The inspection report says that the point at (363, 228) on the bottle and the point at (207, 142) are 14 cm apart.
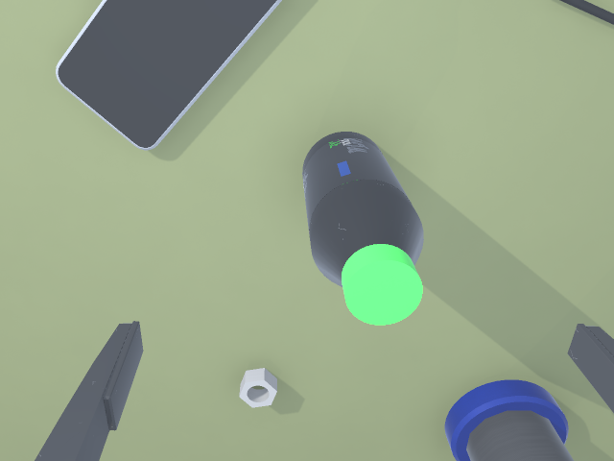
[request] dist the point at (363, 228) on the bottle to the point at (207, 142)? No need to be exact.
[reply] 14 cm.
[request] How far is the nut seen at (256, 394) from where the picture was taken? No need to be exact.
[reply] About 40 cm.
